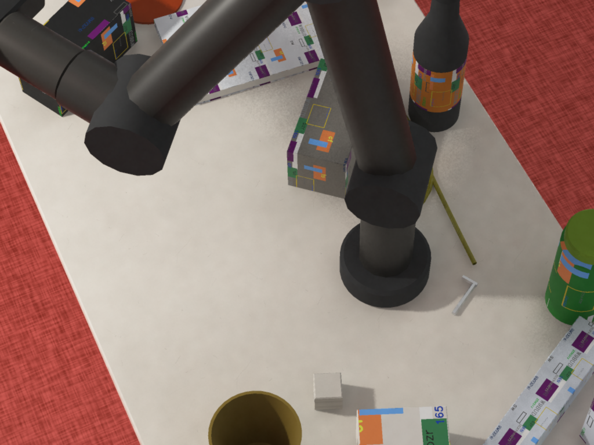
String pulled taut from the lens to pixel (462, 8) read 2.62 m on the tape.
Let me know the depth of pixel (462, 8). 2.62 m
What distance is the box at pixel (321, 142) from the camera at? 1.63 m
